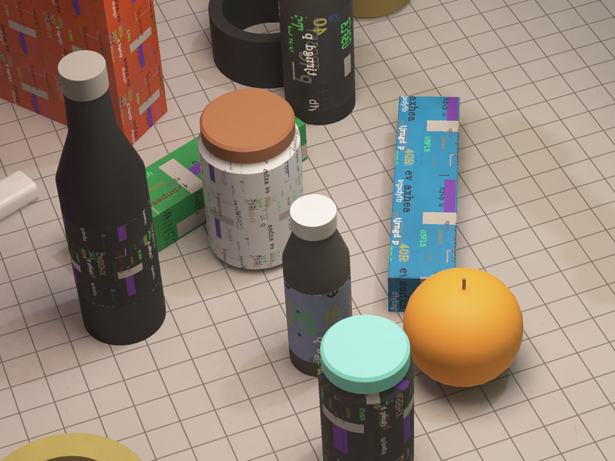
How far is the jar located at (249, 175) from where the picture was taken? around 48.3 inches
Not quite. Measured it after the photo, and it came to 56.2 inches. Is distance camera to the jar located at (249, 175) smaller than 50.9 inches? no
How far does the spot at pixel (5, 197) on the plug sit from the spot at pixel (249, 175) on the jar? around 10.2 inches
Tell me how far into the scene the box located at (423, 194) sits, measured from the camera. around 59.4 inches
